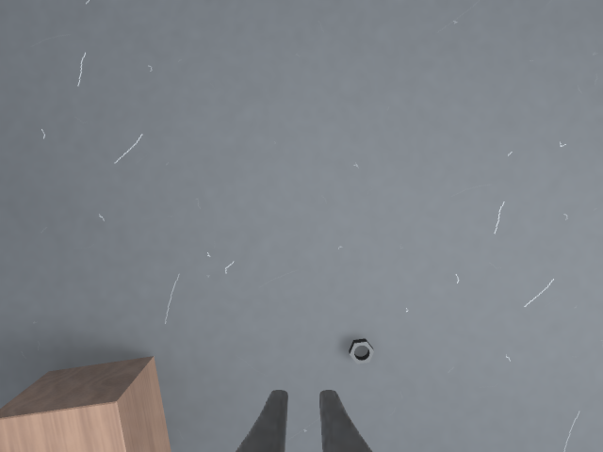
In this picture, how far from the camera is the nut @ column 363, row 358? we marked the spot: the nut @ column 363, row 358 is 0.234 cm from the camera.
0.234 cm can't be right. It looks like about 0.234 m.
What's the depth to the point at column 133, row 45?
Around 0.224 m.
